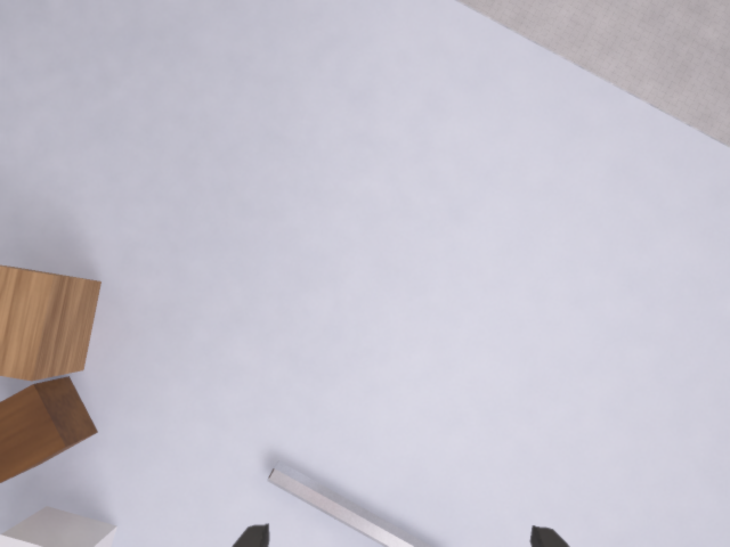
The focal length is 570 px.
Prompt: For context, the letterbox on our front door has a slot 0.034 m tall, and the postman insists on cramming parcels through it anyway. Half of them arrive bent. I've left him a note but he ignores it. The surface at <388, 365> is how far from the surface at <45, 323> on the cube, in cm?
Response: 12.7

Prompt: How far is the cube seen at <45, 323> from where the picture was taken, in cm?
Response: 19.6

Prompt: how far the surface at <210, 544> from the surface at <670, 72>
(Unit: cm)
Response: 133.3

